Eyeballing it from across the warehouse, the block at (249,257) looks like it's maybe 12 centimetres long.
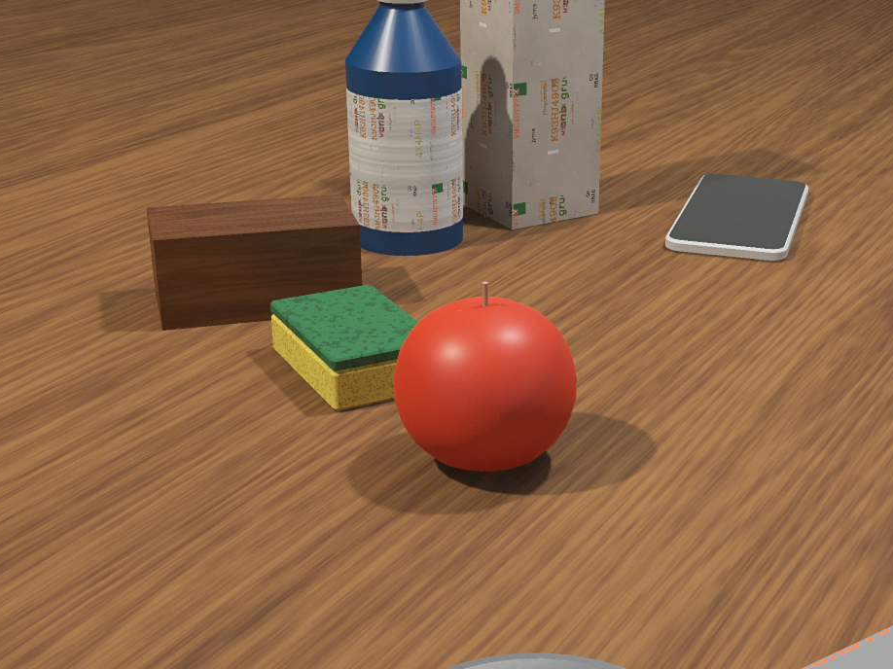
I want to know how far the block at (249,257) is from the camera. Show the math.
True size ≈ 10.6 cm
Edges: (153, 269), (360, 249)
Size in the image = √((360 − 153)² + (269 − 249)²) = 208 px
Focal length ≈ 1440 px
Depth = focal length × true size / size in the image = 1440 × 10.6 / 208 = 73.4 cm
